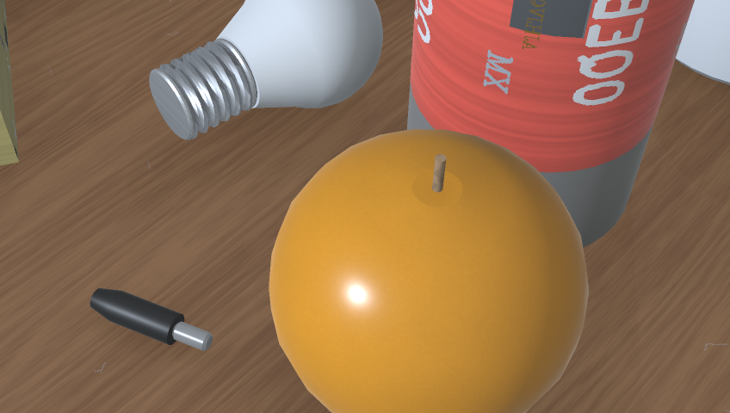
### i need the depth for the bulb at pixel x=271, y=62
12.6 inches

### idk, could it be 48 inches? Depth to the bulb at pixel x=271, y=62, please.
12.6 inches

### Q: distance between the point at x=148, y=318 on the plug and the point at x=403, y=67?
5.6 inches

